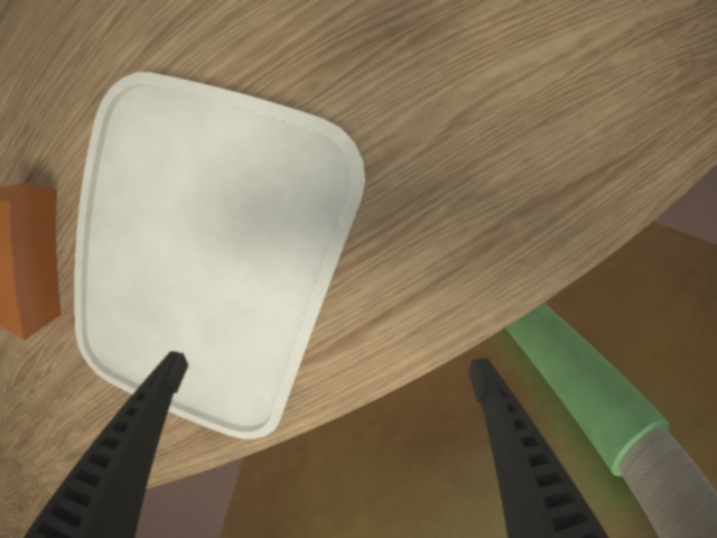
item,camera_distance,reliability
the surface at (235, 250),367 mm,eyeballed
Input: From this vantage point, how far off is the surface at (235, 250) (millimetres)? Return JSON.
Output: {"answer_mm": 210}
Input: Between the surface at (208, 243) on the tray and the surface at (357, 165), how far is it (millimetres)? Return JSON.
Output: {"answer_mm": 106}
